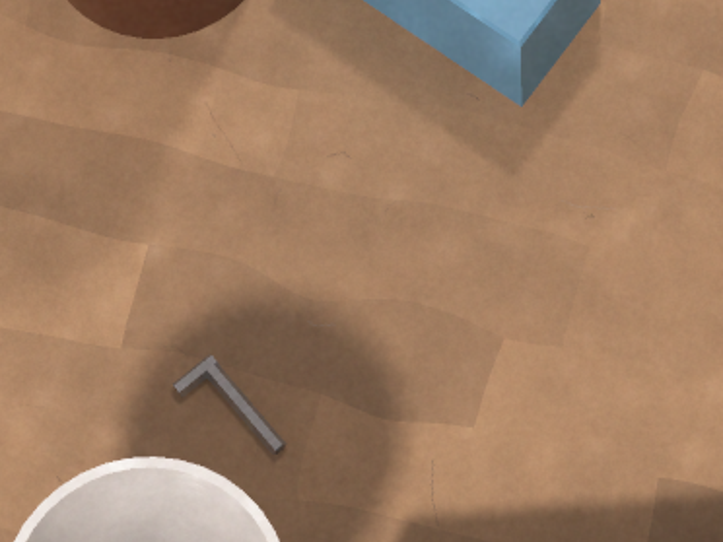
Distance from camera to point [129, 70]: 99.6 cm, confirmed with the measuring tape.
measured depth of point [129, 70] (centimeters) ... 99.6
